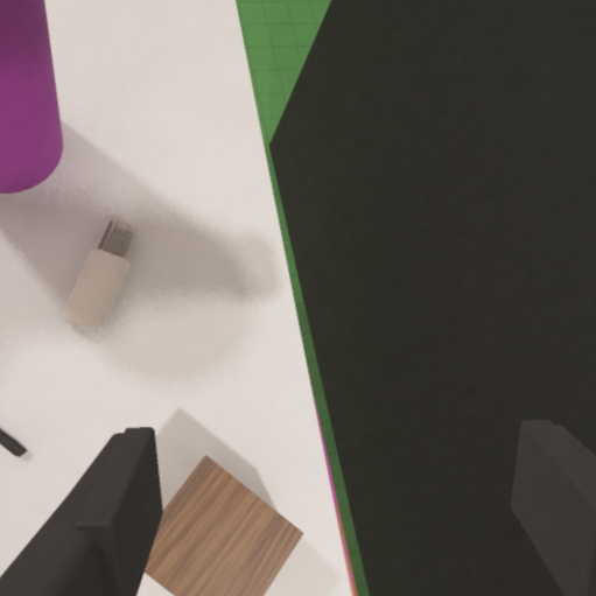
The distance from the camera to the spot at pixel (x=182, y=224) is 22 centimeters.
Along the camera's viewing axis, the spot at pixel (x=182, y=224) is 22 centimeters out.
